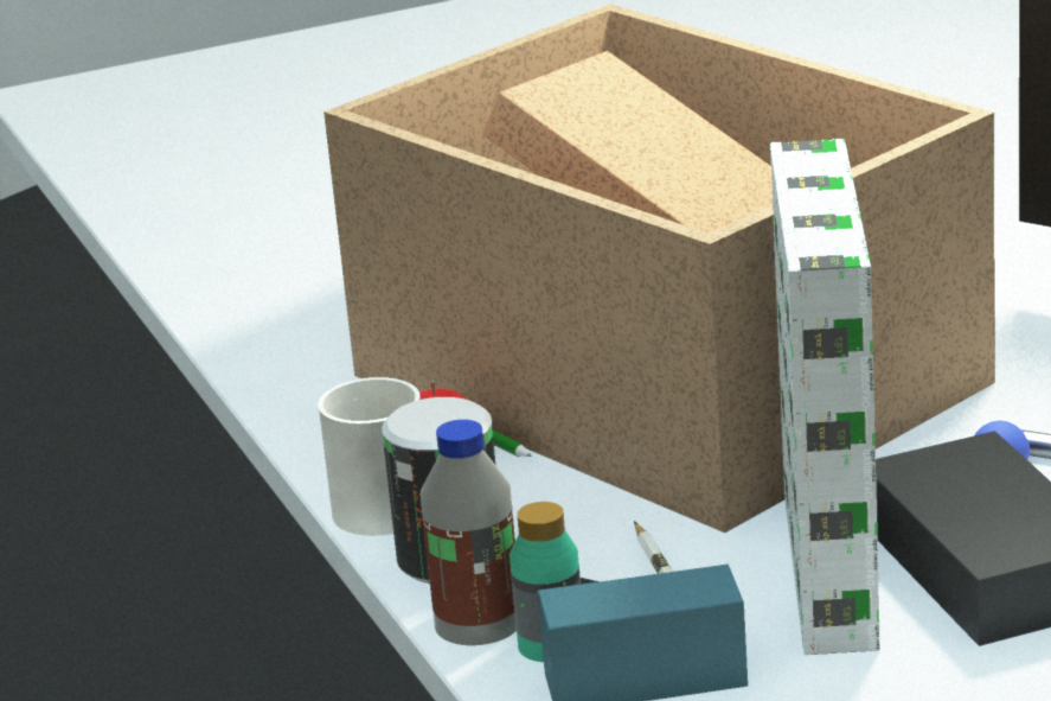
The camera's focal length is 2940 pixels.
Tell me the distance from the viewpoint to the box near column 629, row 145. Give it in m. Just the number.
2.15
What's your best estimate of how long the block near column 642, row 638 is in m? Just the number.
0.13
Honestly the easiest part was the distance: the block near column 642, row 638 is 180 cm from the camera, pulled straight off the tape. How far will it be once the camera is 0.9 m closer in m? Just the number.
0.9
